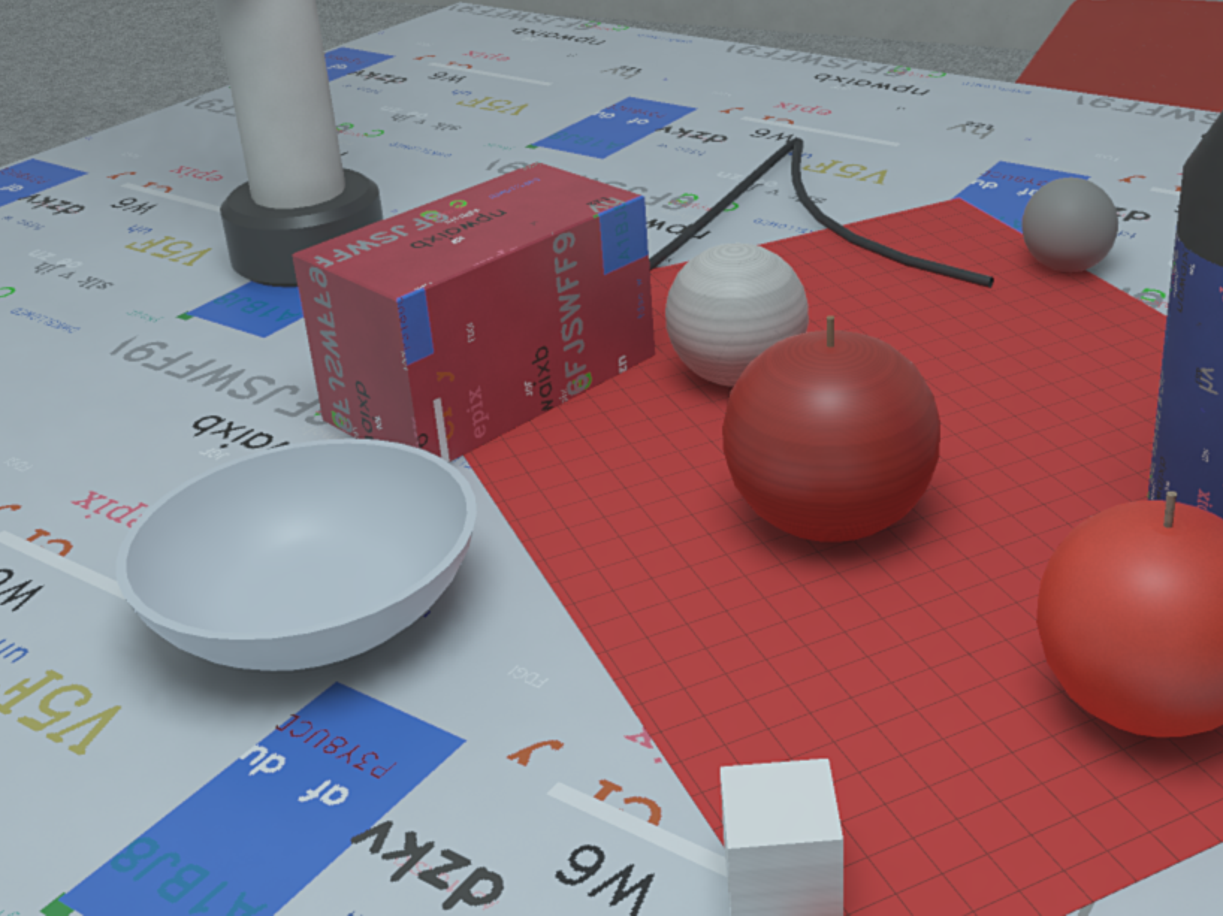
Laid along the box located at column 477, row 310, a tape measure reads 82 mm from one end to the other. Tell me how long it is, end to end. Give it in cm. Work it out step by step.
Actual span ≈ 8.2 cm (as stated)
There's nothing to calculate: the length is 8.2 cm.
